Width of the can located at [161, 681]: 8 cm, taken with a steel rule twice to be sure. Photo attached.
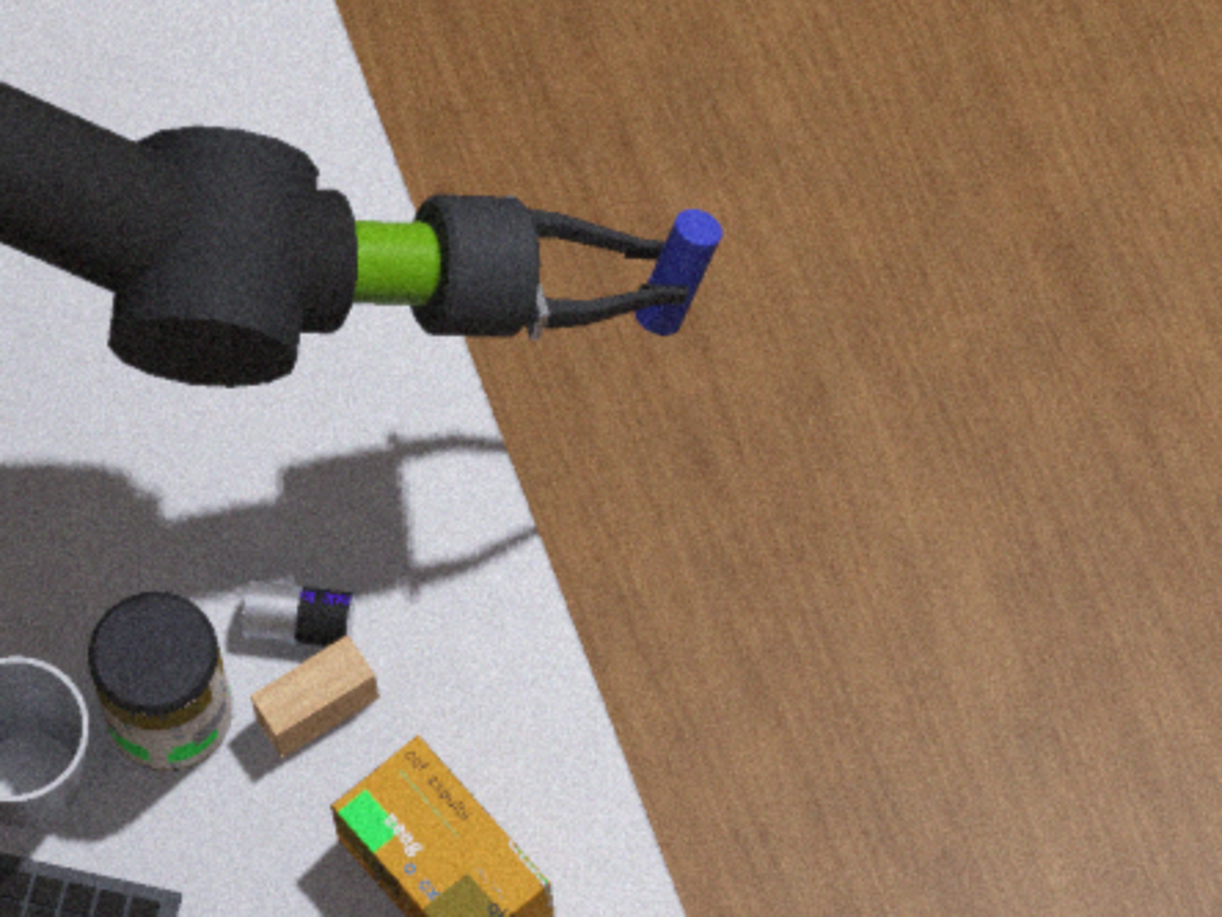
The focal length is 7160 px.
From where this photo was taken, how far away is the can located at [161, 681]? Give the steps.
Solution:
Real size = 8.0 cm (your figure)
Edges: (99, 696), (222, 666)
Size in pixels = sqrt((222 - 99)^2 + (696 - 666)^2) = 127 px
Distance from the camera = focal length * real size / size in pixels = 7160 * 8.0 / 127 = 451.0 cm
